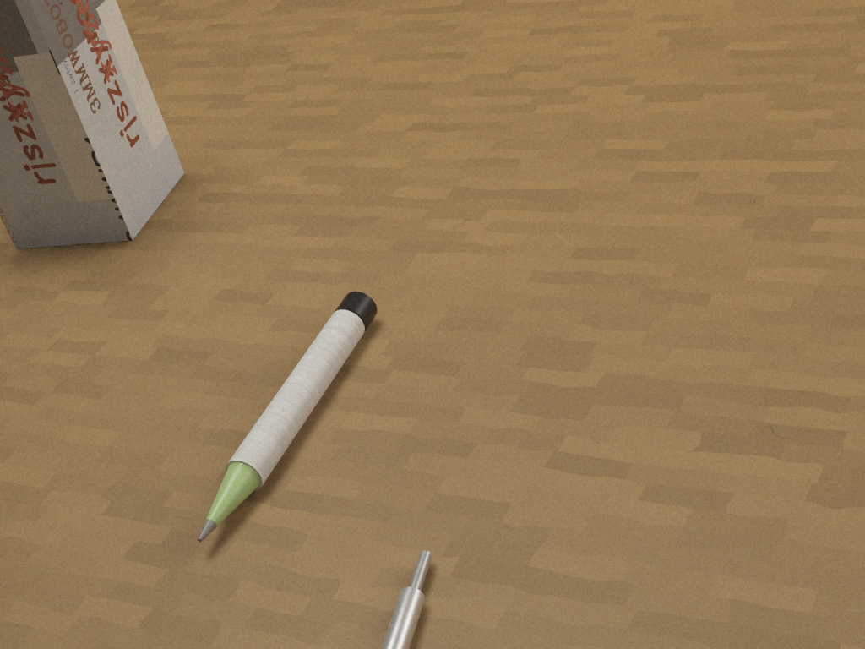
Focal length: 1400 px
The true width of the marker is 0.6 inches.
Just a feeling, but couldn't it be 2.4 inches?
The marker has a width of 0.6 inches.
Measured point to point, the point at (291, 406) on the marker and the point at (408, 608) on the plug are 4.5 inches apart.
